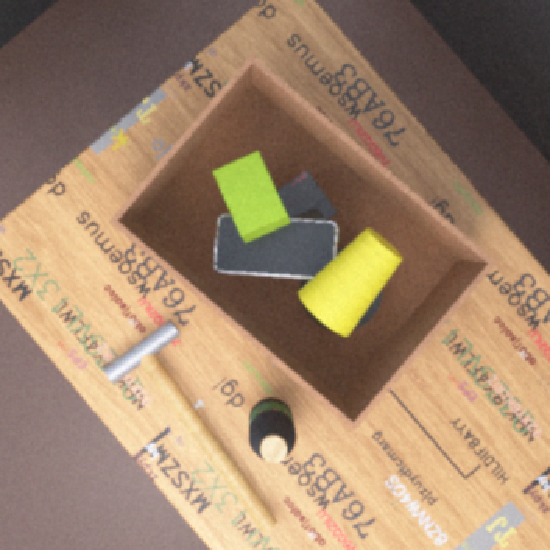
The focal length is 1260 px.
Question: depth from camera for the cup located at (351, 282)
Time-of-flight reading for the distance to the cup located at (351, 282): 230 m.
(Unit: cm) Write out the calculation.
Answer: 230 m can't be right, so I'll go by the picture.
Physical size ≈ 6.6 cm
Edges: (333, 260), (373, 300)
Size in pixels = √((373 - 333)² + (300 - 260)²) = 57 px
Depth = focal length · physical size / size in pixels = 1260 · 6.6 / 57 = 145.9 cm
